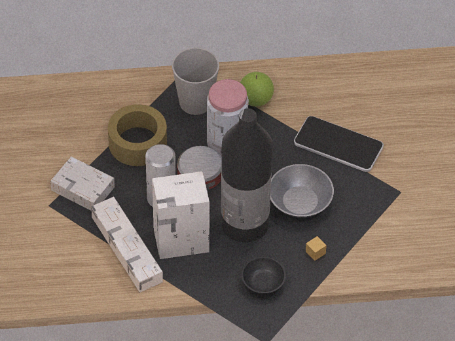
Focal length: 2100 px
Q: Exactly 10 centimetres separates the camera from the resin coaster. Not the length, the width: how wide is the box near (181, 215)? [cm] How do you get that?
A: Depth ≈ 370.4 cm
Opposite edges: (153, 219), (208, 211)
Apparent span = √((208 - 153)² + (219 - 211)²) = 56 px
Physical span = depth × apparent span / focal length = 370.4 × 56 / 2100 = 9.9 cm
